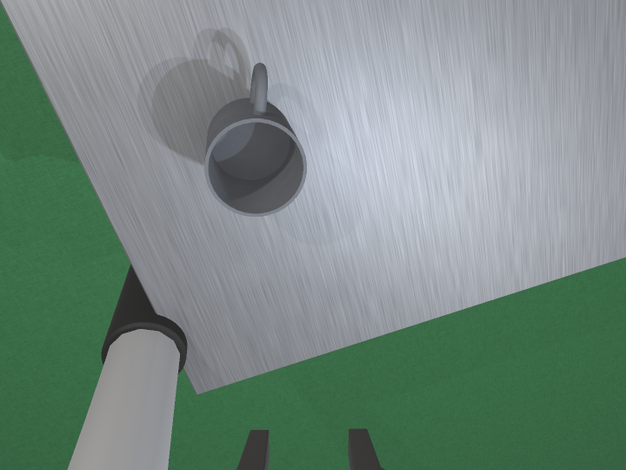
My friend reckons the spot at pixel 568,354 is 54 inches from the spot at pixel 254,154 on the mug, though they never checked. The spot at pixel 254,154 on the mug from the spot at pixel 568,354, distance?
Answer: about 61.8 inches
